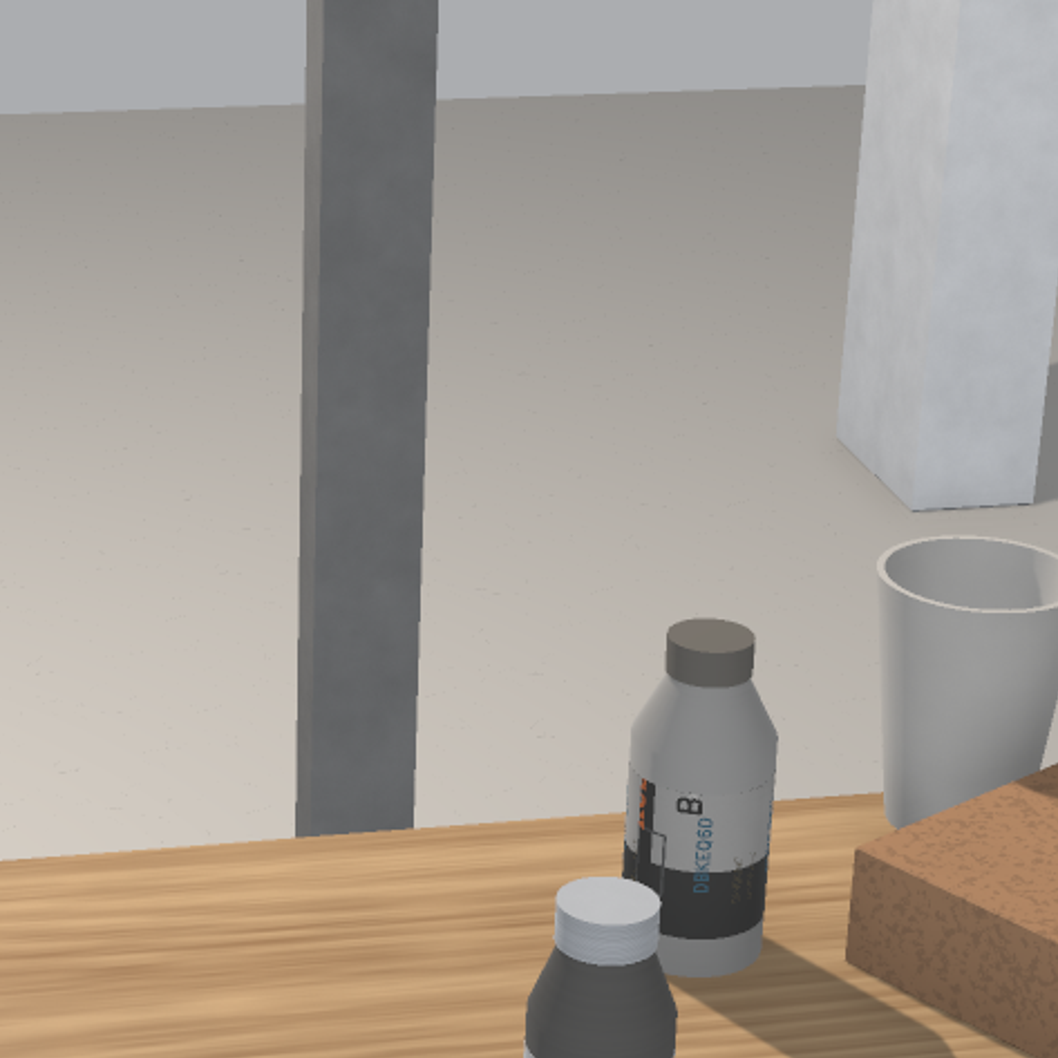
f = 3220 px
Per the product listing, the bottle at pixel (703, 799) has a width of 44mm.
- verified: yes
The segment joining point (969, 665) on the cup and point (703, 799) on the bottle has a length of 127mm.
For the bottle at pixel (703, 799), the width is 44mm.
